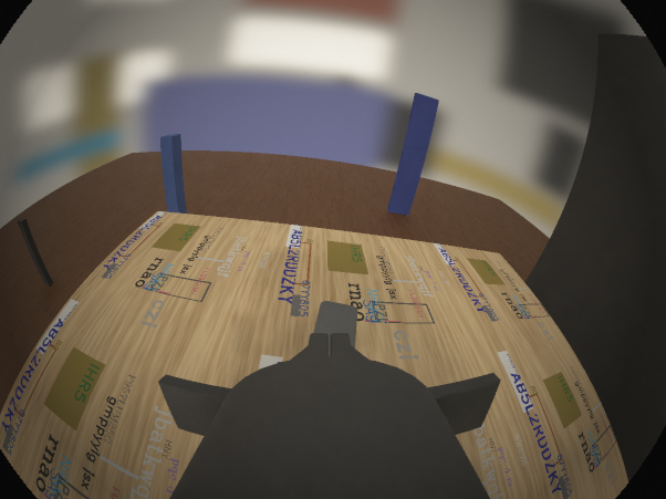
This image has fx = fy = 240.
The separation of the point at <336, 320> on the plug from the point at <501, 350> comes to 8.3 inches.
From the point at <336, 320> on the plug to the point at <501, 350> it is 8.3 inches.
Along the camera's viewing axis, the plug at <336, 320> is 7.2 inches out.
